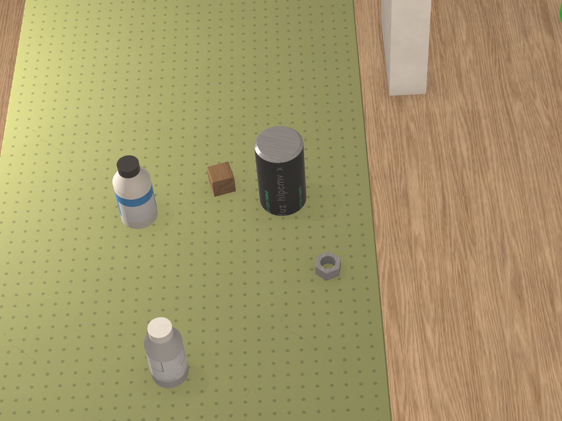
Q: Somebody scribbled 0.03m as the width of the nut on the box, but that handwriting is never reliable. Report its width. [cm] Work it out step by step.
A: Distance from the camera ≈ 161.8 cm
Edge pixels: (315, 265), (340, 265)
Apparent size = 340 − 315 = 25 px
Focal length ≈ 1210 px
Physical size = distance from the camera × apparent size / focal length = 161.8 × 25 / 1210 = 3.3 cm
